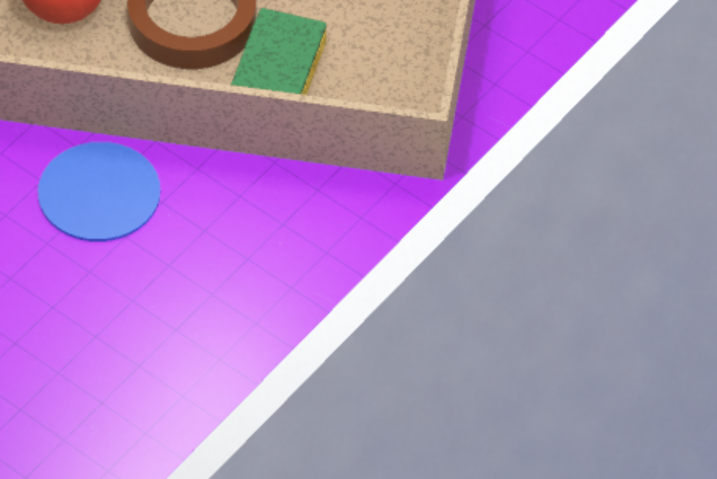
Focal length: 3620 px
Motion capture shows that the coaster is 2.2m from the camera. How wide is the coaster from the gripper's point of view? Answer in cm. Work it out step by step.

Depth ≈ 220.0 cm (given)
Endpoints: (38, 191), (159, 191)
Apparent size = 159 − 38 = 121 px
Physical size = depth × apparent size ÷ focal length = 220.0 × 121 ÷ 3620 = 7.4 cm
